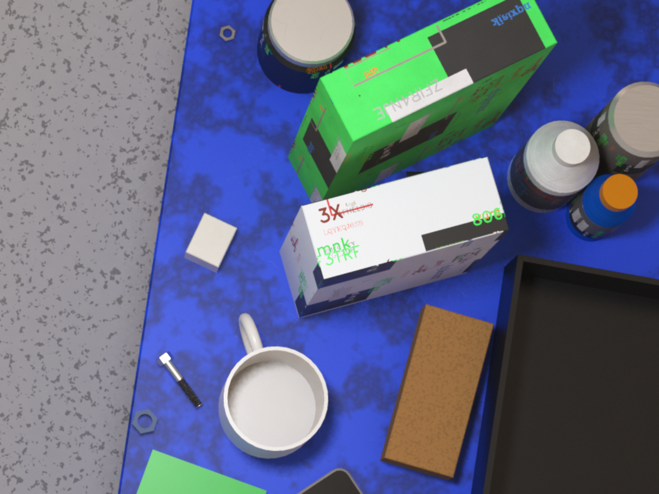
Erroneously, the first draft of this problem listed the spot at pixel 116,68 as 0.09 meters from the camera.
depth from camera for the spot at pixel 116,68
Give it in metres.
2.63
